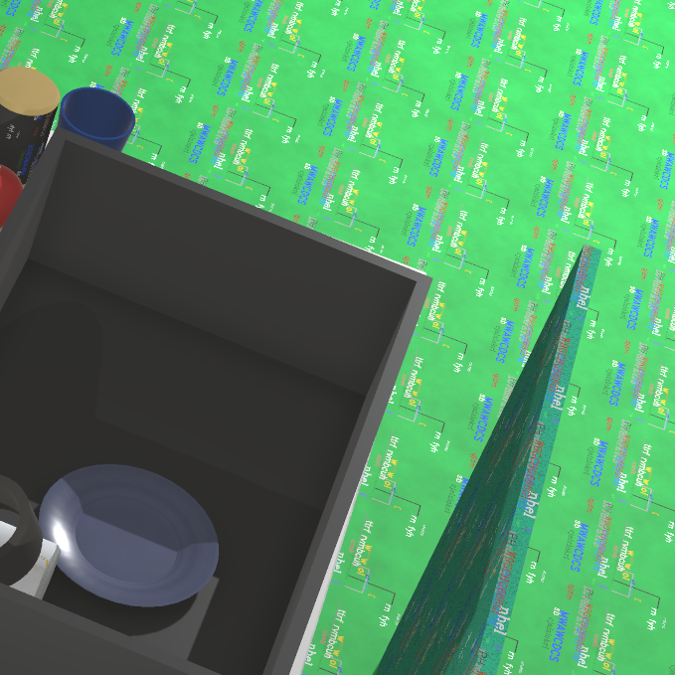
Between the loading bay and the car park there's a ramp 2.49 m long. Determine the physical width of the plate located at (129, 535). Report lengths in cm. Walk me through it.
Distance ≈ 297.6 cm
Opposite edges: (45, 494), (211, 576)
Size in pixels = sqrt((211 - 45)^2 + (576 - 494)^2) = 185 px
Focal length ≈ 3160 px
Actual size = distance * size in pixels / focal length = 297.6 * 185 / 3160 = 17.4 cm
